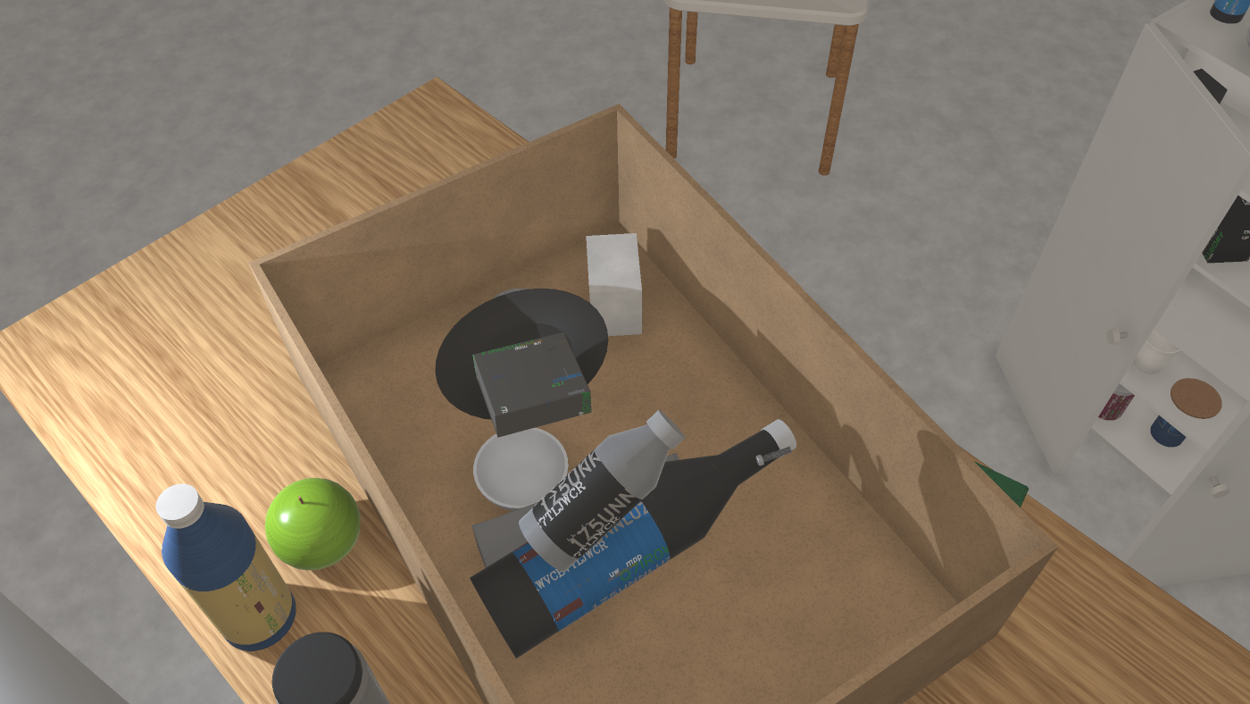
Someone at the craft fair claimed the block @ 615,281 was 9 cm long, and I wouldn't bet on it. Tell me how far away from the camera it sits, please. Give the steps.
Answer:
True size ~ 10.5 cm
Edges: (612, 234), (618, 335)
Size in the image = sqrt((618 - 612)**2 + (335 - 234)**2) = 101 px
Focal length ~ 1040 px
Distance from the camera = focal length * true size / size in the image = 1040 * 10.5 / 101 = 108.1 cm
